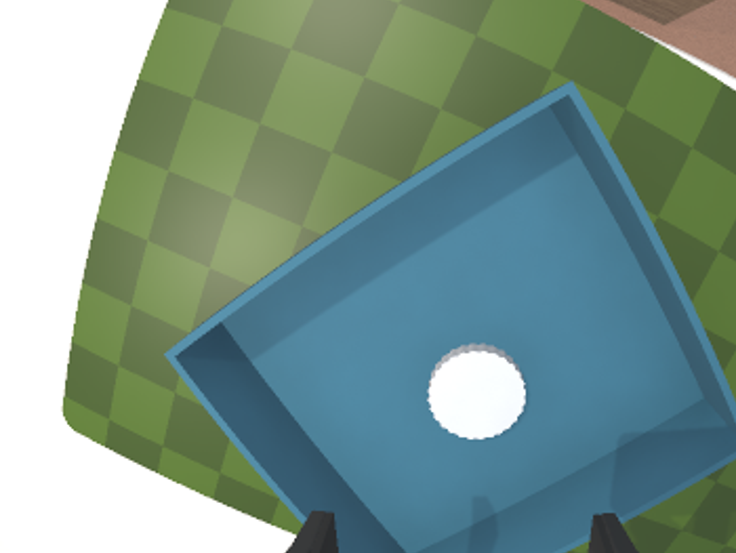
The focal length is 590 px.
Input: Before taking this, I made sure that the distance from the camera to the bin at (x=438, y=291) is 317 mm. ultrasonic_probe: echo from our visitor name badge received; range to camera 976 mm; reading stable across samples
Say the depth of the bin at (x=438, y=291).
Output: The stated value is 317 mm.
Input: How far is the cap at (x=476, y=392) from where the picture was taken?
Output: That's 315 mm.
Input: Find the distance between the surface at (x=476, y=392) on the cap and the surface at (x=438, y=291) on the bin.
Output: I get 59 mm.
